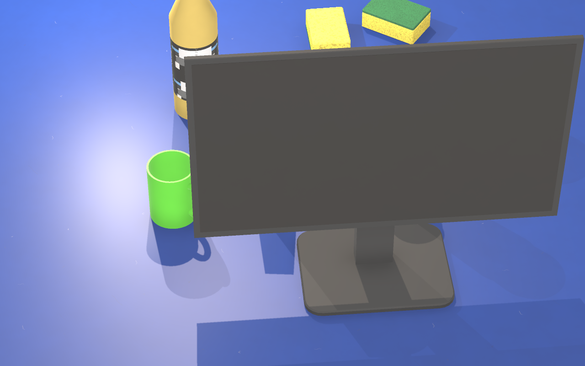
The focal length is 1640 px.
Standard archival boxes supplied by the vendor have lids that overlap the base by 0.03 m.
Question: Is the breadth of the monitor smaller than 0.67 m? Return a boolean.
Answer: True

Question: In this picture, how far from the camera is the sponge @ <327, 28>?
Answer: Close to 2.8 m.

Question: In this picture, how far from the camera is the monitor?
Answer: Roughly 2.27 m from the viewpoint.

